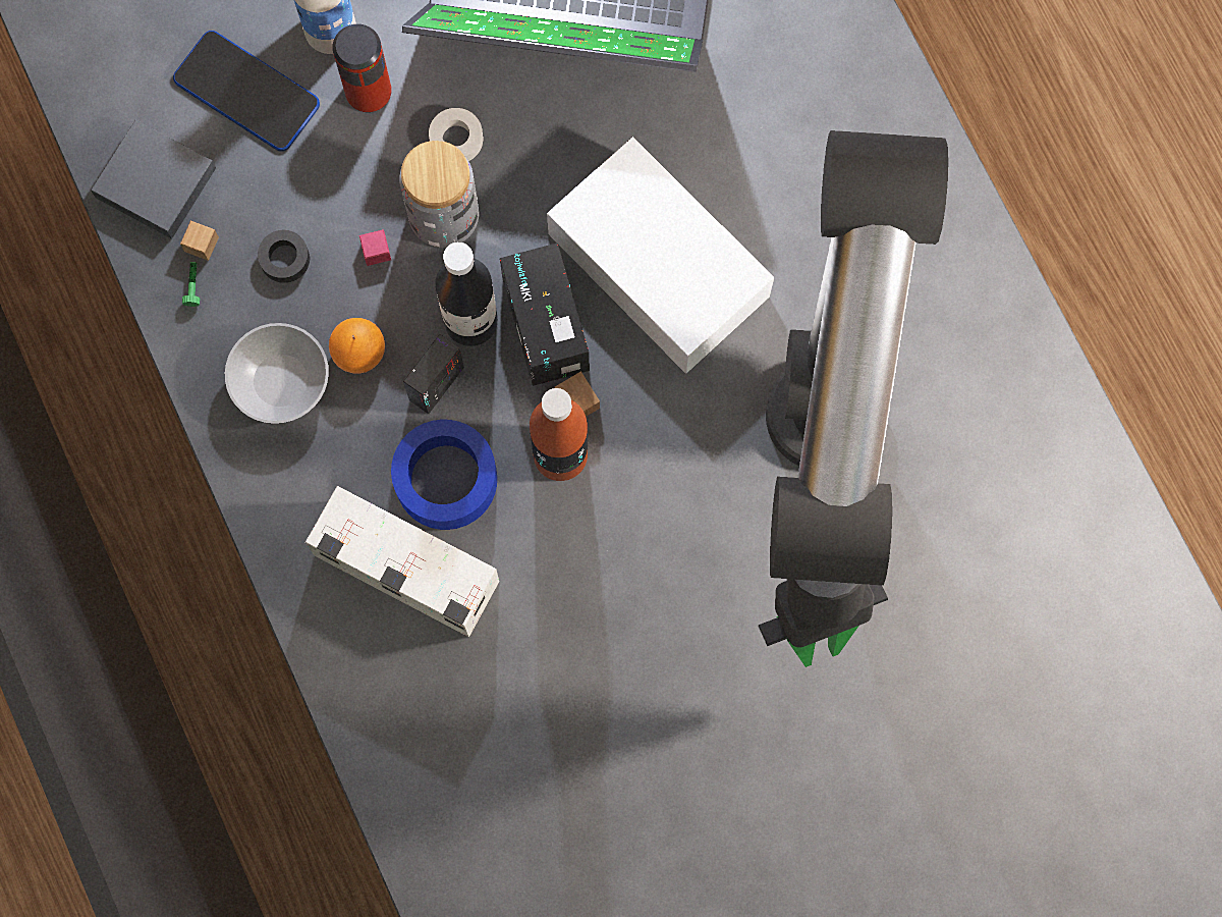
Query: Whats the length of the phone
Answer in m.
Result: The true length of the phone, not its pixel size, is 0.16m.
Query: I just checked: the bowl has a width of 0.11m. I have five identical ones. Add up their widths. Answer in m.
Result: Going by the figure you gave, it's 0.55m.
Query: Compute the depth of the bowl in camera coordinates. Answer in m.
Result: The camera sees the bowl at a depth of 2.47m.
